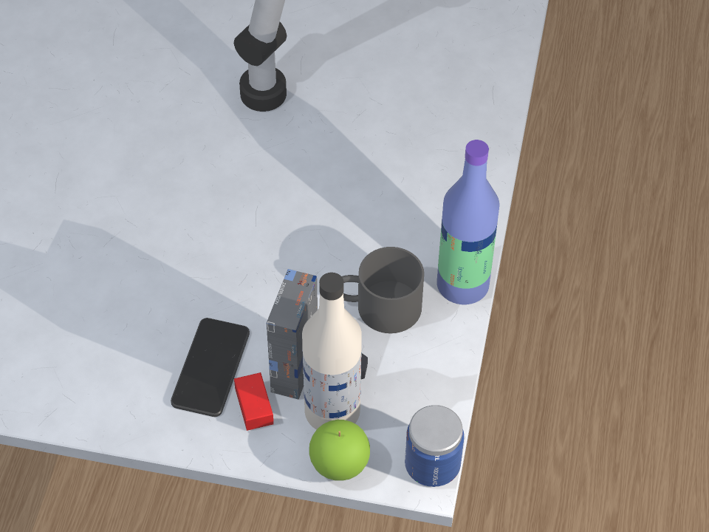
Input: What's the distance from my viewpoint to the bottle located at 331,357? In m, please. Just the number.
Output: 2.07
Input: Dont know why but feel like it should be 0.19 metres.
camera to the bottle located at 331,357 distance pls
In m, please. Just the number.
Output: 2.07
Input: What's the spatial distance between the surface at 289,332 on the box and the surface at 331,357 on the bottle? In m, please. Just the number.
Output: 0.08
